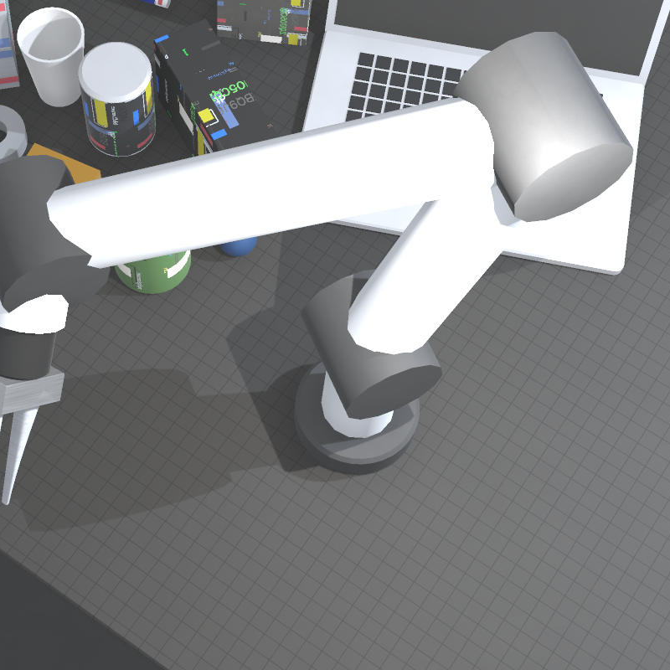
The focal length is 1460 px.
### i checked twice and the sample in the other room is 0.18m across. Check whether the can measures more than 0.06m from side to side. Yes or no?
yes

